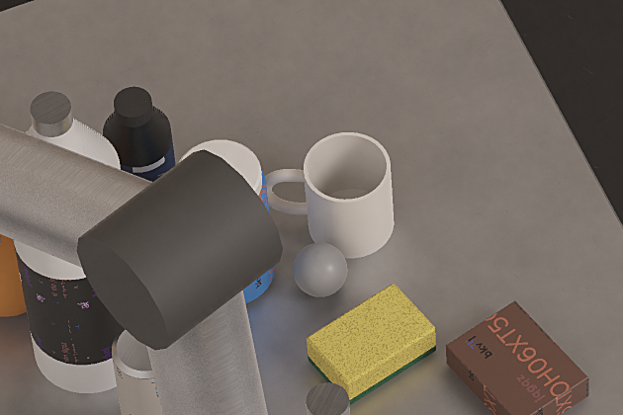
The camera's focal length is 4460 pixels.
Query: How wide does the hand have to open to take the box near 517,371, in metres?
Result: 0.1 m.
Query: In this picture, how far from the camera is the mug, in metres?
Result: 3.56 m.
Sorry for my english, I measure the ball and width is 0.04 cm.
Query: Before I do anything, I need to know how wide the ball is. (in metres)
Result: I think there's been a mix-up: it looks like 0.04 m, not 0.04 cm.
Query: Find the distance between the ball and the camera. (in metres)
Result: 3.48 m.
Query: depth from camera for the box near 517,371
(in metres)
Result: 3.42 m.
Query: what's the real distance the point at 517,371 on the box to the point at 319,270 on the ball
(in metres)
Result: 0.18 m.
